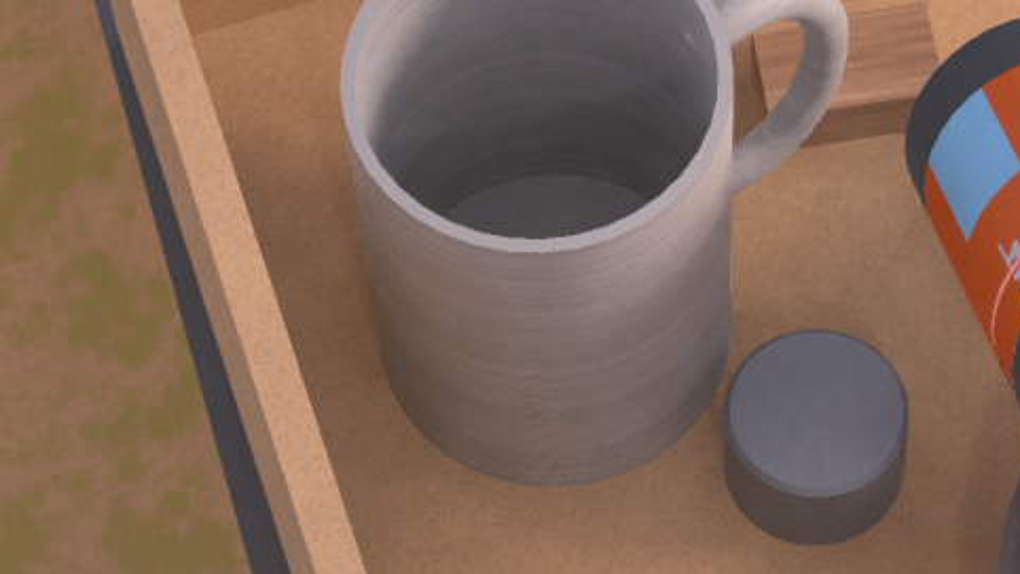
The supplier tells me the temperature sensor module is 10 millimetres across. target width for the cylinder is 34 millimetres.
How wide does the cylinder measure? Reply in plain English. Width-wise, the cylinder comes in at 39 millimetres.
